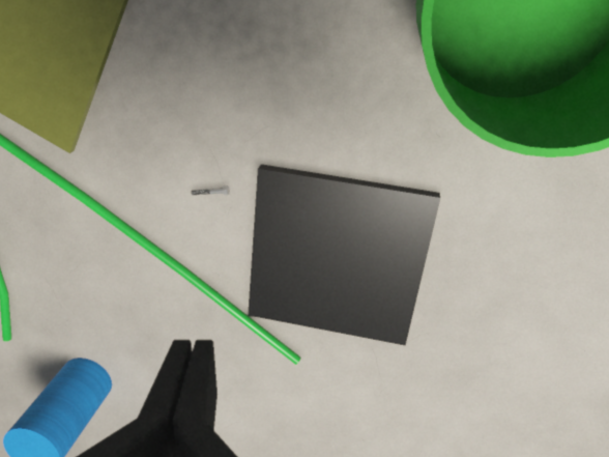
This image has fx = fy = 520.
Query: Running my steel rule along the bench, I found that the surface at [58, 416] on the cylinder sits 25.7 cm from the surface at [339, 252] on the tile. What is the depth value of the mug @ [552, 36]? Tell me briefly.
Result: 28.6 cm from the camera.
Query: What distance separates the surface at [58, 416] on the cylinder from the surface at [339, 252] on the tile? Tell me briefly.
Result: 25.7 cm, as you mentioned.
